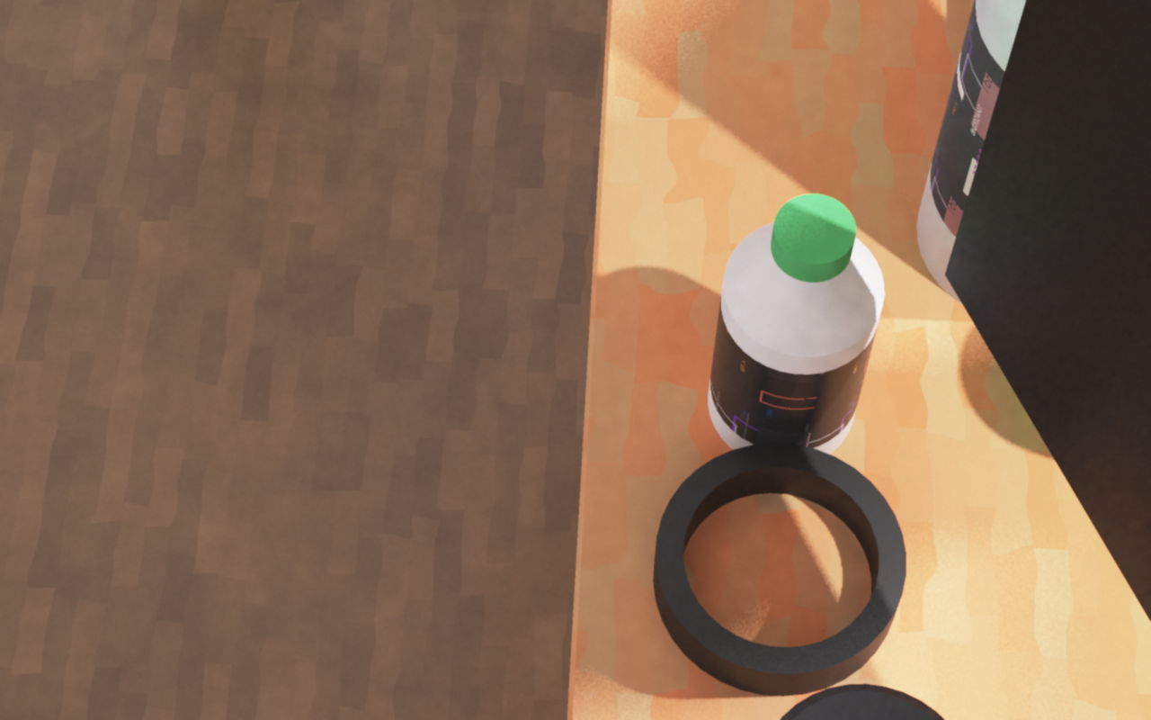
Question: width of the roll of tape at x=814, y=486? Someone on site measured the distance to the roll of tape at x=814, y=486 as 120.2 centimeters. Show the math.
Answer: Depth ≈ 120.2 cm (as stated)
Edges: (657, 539), (900, 600)
Span in the image = sqrt((900 - 657)^2 + (600 - 539)^2) = 251 px
Focal length ≈ 2290 px
True span = depth * span in the image / focal length = 120.2 * 251 / 2290 = 13.2 cm
